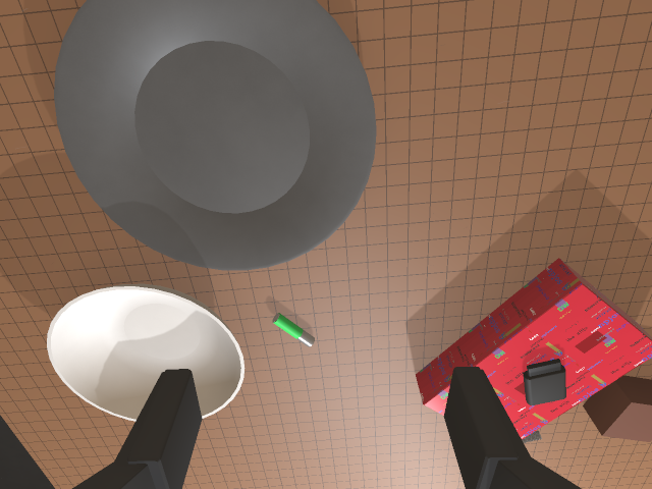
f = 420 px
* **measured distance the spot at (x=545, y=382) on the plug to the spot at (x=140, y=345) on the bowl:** 37 centimeters
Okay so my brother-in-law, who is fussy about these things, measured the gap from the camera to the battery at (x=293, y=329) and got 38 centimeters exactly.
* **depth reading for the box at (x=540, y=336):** 35 centimeters
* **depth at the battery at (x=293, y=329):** 38 centimeters
